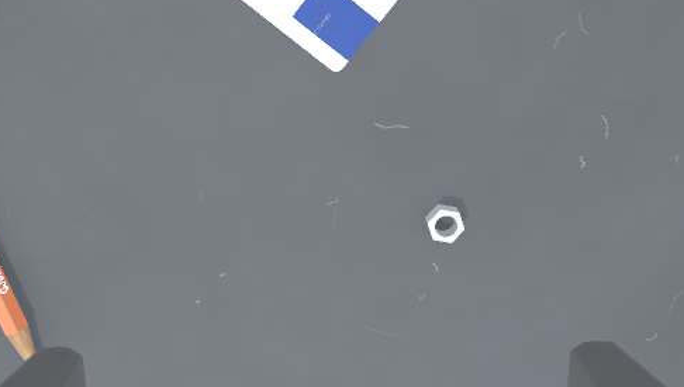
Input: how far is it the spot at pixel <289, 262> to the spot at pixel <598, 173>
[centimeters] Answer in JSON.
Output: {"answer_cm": 12.7}
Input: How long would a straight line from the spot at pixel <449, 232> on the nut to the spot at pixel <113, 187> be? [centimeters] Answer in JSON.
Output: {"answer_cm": 13.4}
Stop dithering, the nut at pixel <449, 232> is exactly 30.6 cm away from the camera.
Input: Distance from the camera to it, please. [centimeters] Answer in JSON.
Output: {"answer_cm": 30.6}
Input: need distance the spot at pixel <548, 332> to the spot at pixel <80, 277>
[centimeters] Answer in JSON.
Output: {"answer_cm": 19.5}
